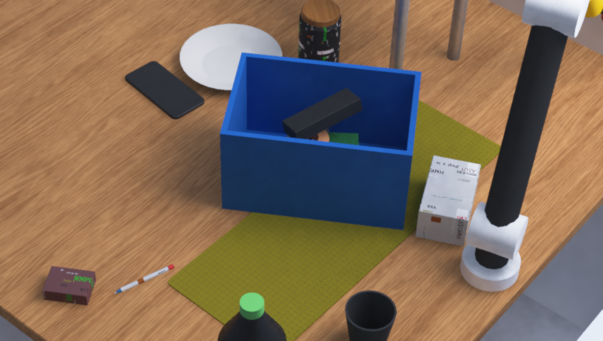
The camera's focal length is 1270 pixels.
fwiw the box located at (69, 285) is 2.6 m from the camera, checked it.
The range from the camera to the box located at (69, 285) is 2.6 m.
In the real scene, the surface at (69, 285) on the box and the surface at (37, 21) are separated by 0.9 m, point to point.
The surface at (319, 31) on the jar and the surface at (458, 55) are 0.4 m apart.
